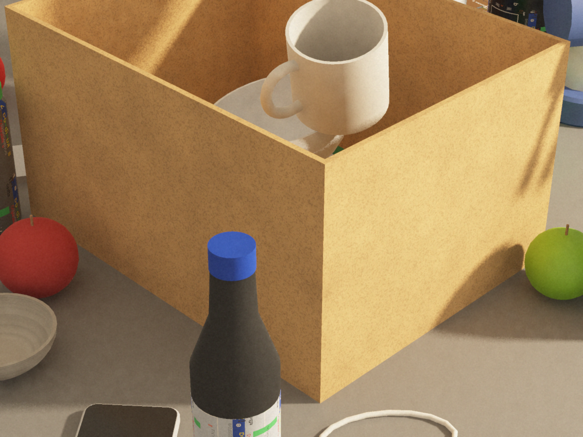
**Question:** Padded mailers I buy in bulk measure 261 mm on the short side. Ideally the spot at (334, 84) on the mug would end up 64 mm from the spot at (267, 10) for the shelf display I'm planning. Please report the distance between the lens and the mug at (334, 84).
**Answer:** 1027 mm.

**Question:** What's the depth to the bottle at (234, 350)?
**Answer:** 785 mm.

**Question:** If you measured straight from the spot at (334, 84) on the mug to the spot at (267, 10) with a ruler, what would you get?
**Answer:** 311 mm.

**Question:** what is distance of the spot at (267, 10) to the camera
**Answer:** 1313 mm.

